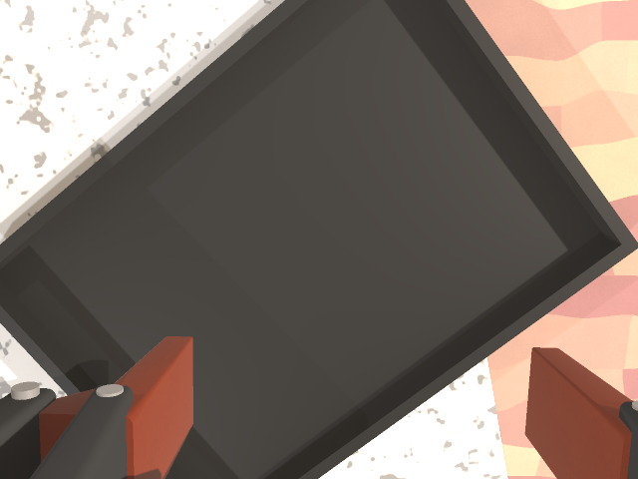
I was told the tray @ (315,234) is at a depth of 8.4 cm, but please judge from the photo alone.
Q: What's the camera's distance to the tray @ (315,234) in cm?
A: 24.6
